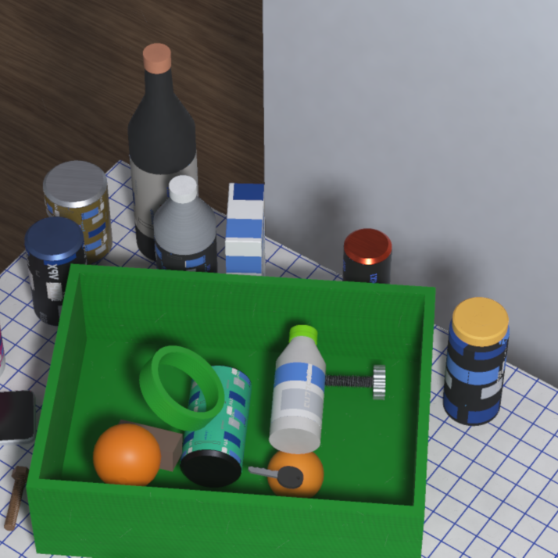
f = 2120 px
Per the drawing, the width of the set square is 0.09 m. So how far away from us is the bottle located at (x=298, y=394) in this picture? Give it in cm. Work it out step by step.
Actual span ≈ 5.3 cm
Edge pixels: (273, 387), (324, 391)
Span in pixels = √((324 - 273)² + (391 - 387)²) = 51 px
Distance from the camera = focal length × actual span / span in pixels = 2120 × 5.3 / 51 = 220.3 cm
